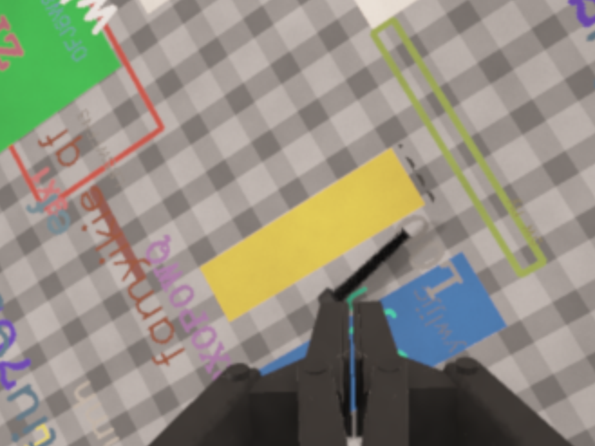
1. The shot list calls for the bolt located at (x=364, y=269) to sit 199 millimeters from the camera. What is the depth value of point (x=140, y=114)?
Maybe 260 millimeters.
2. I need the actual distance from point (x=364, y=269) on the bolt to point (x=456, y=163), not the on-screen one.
My estimate is 56 millimeters.
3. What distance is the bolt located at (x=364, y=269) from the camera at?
About 219 millimeters from the camera.
